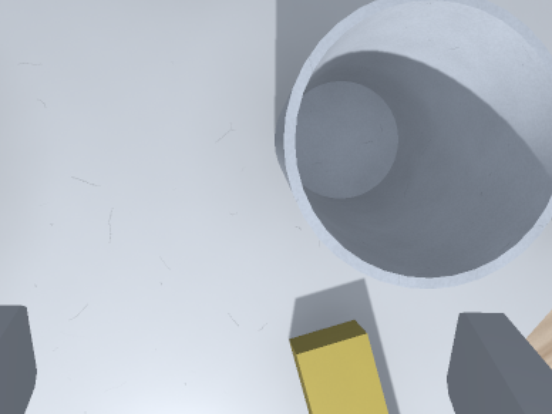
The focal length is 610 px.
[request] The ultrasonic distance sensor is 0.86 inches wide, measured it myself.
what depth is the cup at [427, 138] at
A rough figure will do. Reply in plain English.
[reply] Approximately 9 inches.
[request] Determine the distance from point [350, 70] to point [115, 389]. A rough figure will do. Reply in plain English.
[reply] Looks like 6 inches.
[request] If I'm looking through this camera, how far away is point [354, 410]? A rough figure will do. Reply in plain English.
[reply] The depth is 10 inches.
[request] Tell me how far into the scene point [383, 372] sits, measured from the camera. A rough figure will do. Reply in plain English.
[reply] Maybe 11 inches.
